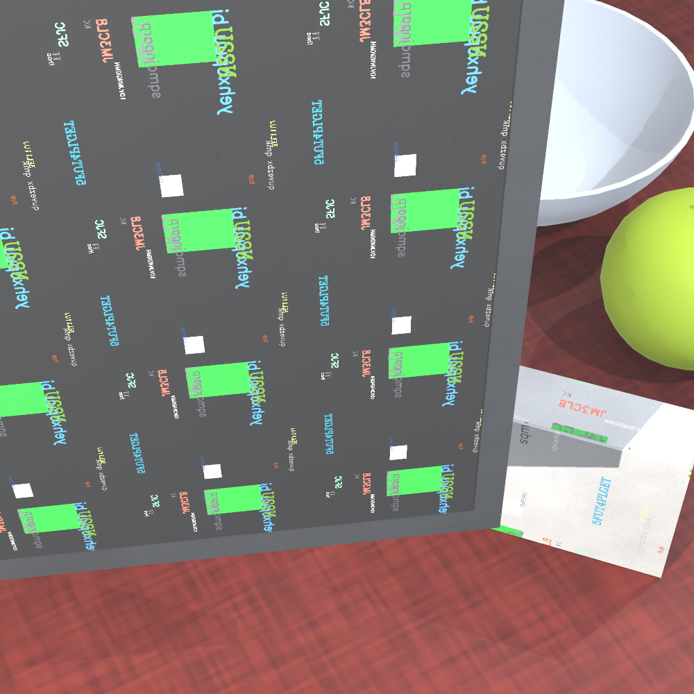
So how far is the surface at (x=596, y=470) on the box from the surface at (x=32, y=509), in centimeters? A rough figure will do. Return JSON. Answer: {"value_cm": 21}
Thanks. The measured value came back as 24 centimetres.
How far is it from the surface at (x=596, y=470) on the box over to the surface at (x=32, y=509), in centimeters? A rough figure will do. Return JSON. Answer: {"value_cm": 24}
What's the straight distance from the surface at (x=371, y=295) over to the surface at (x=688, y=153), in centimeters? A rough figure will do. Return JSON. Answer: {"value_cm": 47}
